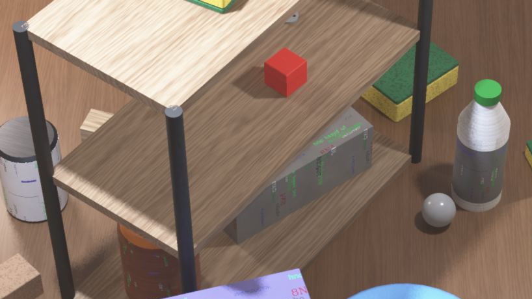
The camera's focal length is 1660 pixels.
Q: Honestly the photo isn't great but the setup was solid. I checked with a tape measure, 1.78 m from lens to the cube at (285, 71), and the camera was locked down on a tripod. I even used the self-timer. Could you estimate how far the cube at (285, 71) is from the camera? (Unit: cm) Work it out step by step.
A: Depth = 178.0 cm (given)
So the depth is 178.0 cm.
